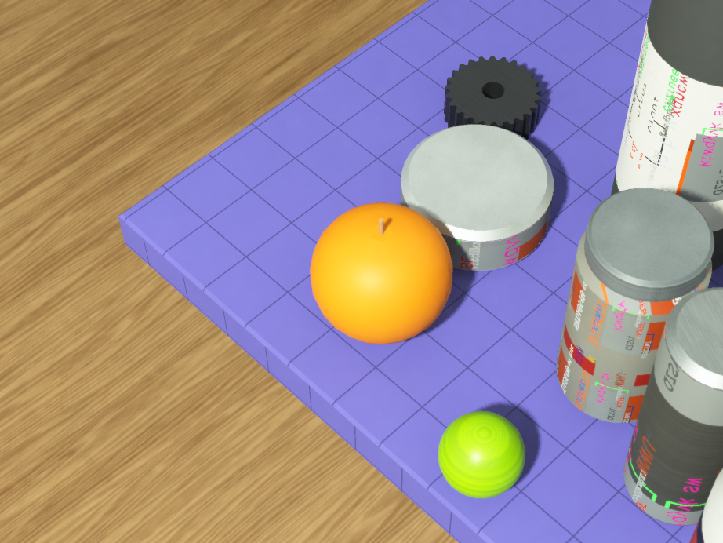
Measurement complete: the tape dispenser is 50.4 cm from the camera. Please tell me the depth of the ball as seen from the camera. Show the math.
Physical span ~ 4.2 cm
Edge pixels: (438, 454), (524, 454)
Span in the image = 524 - 438 = 86 px
Focal length ~ 1370 px
Depth = focal length * physical span / span in the image = 1370 * 4.2 / 86 = 66.9 cm
